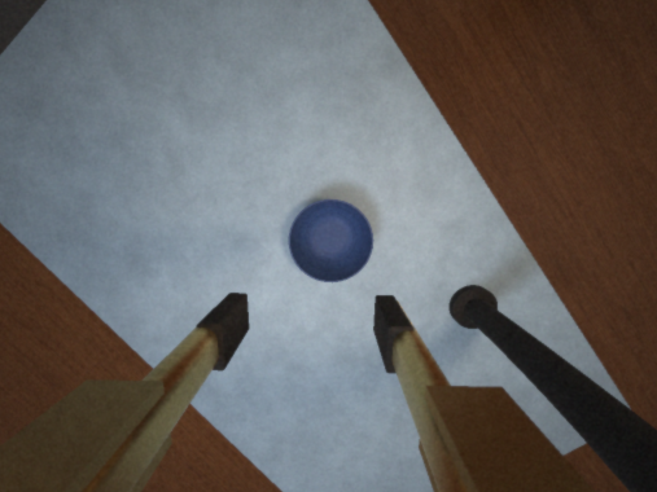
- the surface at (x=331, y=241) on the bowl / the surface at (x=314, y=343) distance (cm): 23.2
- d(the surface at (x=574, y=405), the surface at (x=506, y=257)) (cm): 31
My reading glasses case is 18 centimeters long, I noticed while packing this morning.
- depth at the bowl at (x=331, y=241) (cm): 48.4
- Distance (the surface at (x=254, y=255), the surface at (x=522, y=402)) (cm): 68.6
